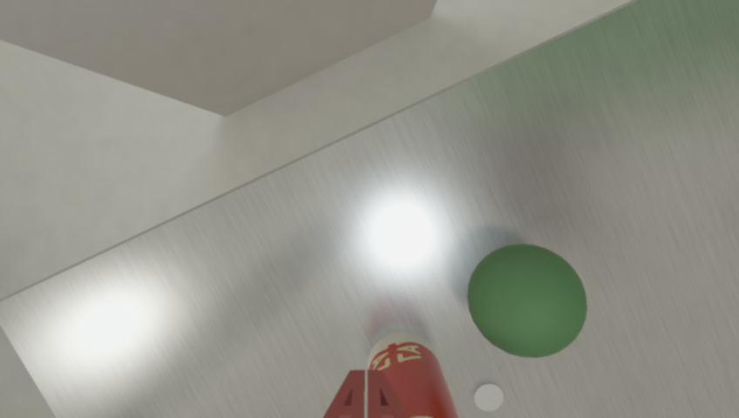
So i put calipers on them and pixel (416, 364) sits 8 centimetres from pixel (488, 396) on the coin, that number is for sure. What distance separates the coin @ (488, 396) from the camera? 26 centimetres.
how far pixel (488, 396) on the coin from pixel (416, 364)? 8 centimetres.
